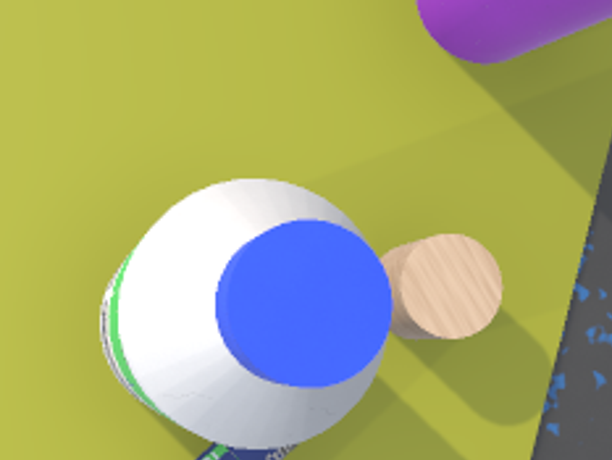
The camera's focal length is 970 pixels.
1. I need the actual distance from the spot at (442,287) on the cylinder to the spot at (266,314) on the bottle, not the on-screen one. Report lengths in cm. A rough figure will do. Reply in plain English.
About 14 cm, straight-line.
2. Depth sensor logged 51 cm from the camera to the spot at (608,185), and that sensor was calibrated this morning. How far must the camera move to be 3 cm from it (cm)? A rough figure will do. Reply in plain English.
That would be 48 cm.
